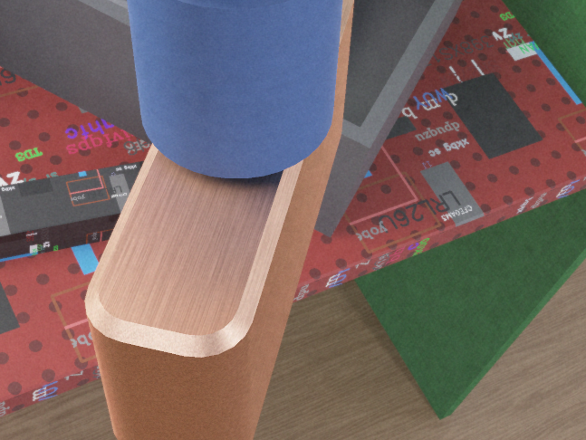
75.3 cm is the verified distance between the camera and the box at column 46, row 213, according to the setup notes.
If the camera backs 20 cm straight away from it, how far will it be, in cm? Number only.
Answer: 95.3
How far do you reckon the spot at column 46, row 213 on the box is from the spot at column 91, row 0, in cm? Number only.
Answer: 16.2
